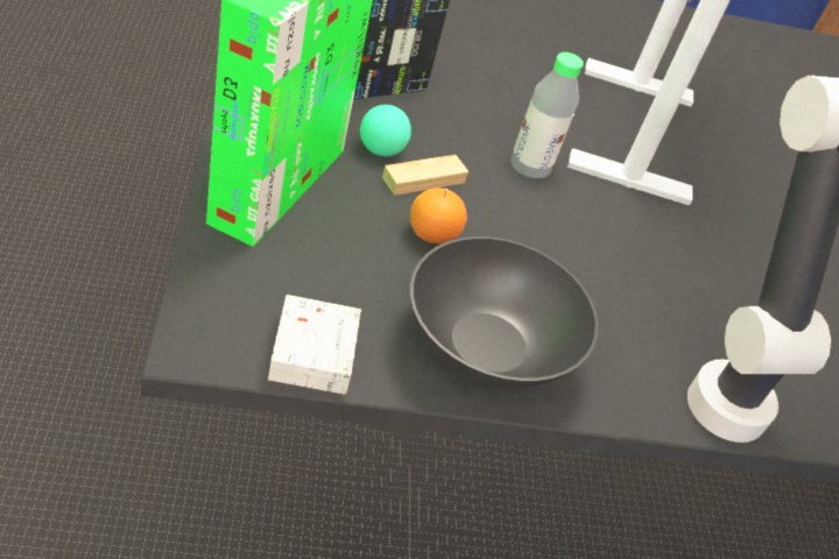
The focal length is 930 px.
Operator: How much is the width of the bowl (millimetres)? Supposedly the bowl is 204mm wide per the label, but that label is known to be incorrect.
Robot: 180mm
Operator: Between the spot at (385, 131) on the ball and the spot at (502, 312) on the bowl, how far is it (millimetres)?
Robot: 264mm
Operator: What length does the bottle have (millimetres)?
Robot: 157mm
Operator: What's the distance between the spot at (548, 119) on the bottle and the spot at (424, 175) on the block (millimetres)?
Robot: 160mm
